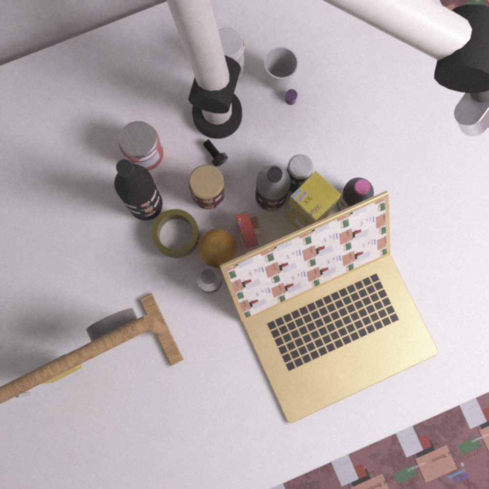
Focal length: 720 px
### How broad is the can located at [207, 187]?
7 centimeters

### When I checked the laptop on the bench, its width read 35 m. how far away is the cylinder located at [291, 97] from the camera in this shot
161 centimeters

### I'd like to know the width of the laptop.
About 35 centimeters, going by the photo. Is 35 m a typo?

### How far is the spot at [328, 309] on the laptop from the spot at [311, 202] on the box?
27 centimeters

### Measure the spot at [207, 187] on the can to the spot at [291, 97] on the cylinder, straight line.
30 centimeters

